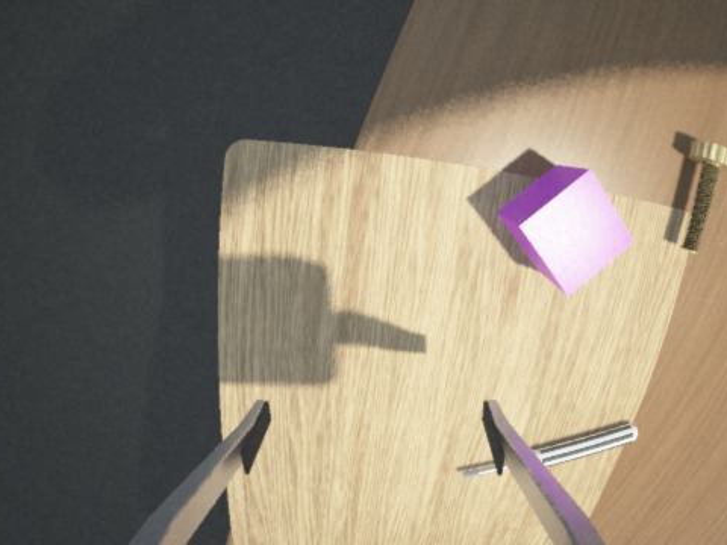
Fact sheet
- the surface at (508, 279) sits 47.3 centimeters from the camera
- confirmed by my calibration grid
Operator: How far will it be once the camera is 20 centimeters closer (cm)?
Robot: 27.3
